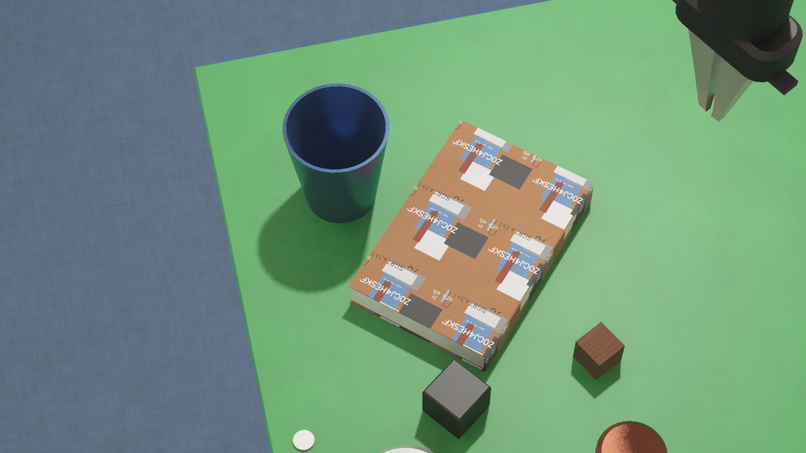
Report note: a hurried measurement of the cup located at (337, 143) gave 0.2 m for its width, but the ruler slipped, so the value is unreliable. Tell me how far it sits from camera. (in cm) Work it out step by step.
Real span ≈ 8.6 cm
Opposite edges: (294, 168), (388, 134)
Span in pixels = √((388 - 294)² + (168 - 134)²) = 100 px
Focal length ≈ 1660 px
Depth = focal length · real span / span in pixels = 1660 · 8.6 / 100 = 142.8 cm
